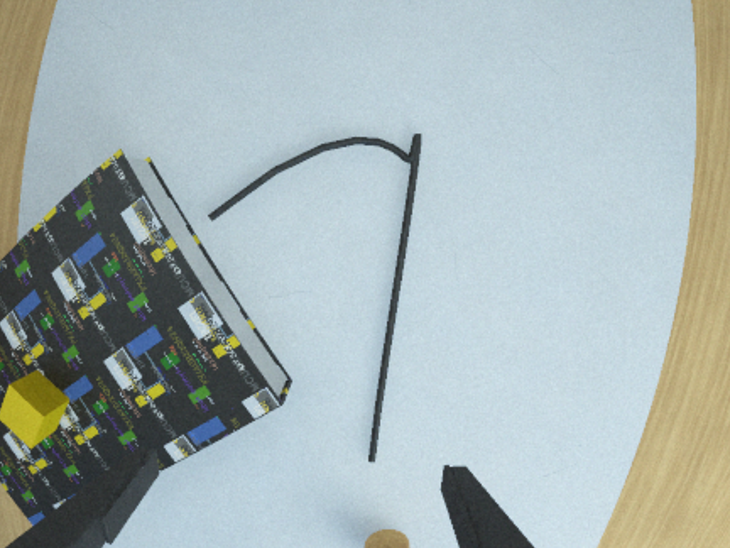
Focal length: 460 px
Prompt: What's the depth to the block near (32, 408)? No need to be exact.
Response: 17 centimetres

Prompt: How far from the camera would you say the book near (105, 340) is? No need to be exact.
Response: 19 centimetres

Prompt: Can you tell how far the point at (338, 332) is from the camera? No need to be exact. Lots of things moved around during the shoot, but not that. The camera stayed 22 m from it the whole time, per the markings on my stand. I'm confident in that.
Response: About 22 centimetres, going by the photo. Is 22 m a typo?

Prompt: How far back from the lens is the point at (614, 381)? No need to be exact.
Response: 23 centimetres

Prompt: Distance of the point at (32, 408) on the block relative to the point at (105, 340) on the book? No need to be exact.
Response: 5 centimetres

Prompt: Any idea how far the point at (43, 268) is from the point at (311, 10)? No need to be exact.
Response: 18 centimetres

